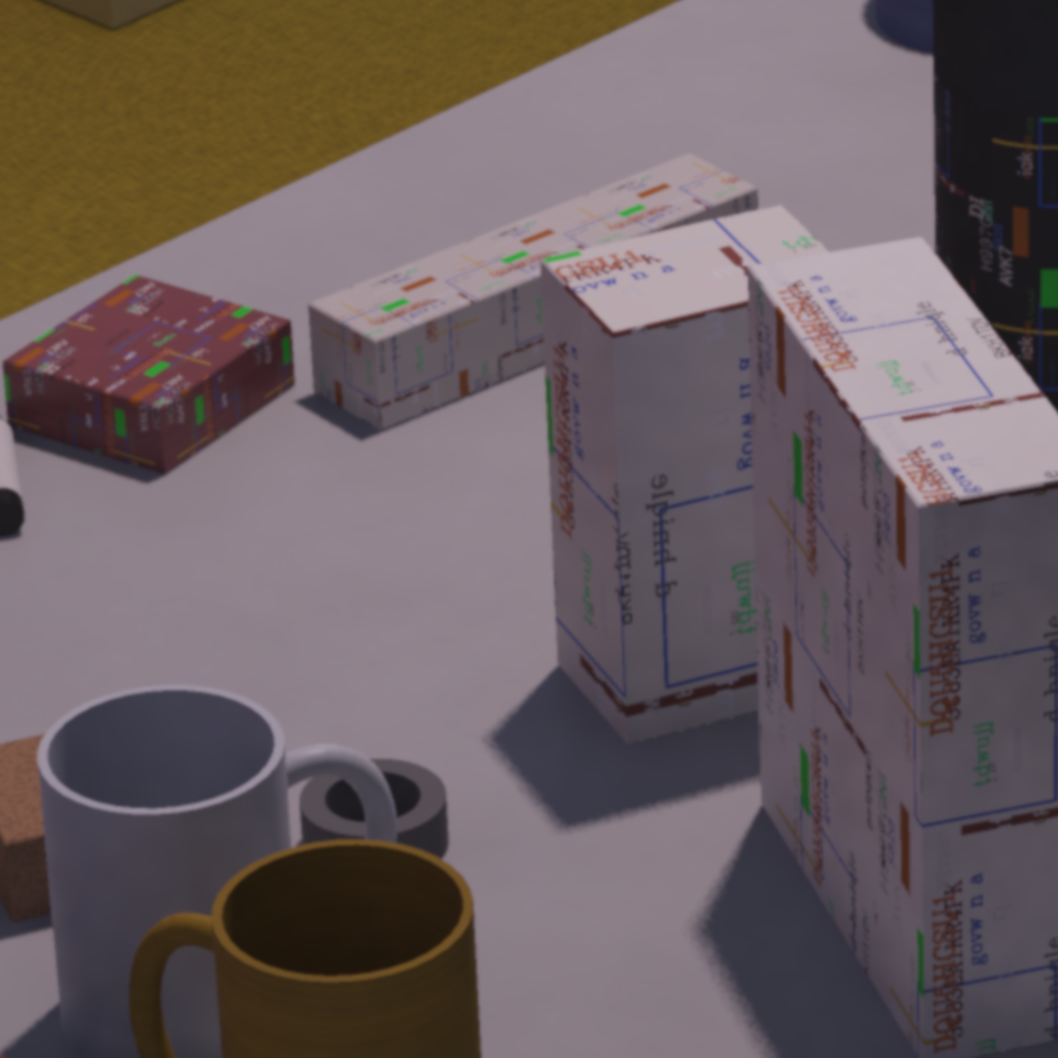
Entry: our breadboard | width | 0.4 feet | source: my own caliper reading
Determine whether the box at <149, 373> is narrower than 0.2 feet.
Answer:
No
